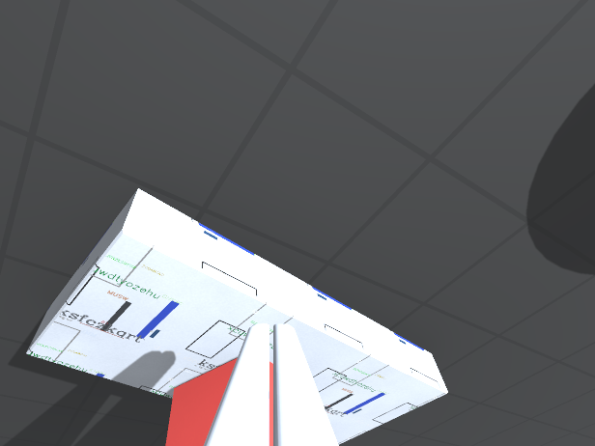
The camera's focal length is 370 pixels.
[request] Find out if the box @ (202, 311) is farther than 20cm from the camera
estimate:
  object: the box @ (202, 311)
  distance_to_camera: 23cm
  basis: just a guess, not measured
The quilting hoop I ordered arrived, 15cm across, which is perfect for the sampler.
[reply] no
